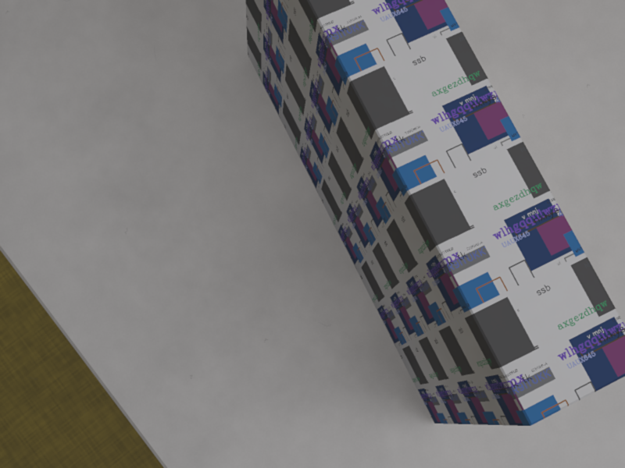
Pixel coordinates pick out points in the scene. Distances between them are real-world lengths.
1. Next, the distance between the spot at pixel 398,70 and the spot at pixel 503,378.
Around 14.4 centimeters
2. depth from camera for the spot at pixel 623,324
Around 38.1 centimeters
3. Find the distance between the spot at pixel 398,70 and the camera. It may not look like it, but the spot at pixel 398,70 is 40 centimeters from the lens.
40 centimeters
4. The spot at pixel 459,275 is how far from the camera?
Around 38.2 centimeters
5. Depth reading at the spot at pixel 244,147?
Around 60.8 centimeters
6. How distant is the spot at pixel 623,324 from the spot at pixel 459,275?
Around 7.4 centimeters
